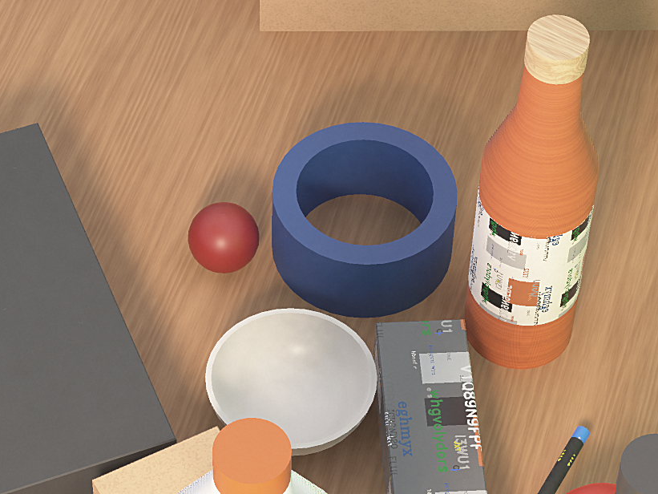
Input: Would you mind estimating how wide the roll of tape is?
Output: 0.1 m
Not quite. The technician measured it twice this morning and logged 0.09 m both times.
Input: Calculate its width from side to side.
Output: 0.09 m
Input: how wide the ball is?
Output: 0.03 m
